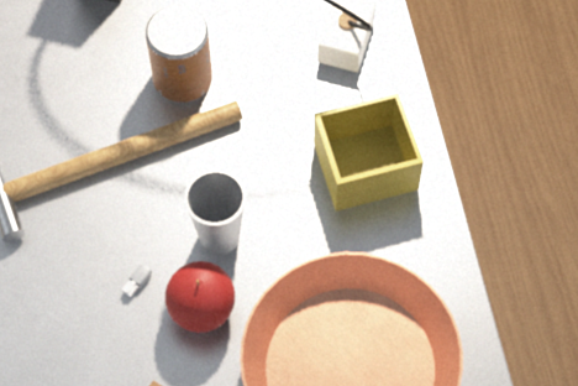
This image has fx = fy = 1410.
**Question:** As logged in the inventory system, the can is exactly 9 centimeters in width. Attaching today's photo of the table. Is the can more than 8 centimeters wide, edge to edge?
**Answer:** yes

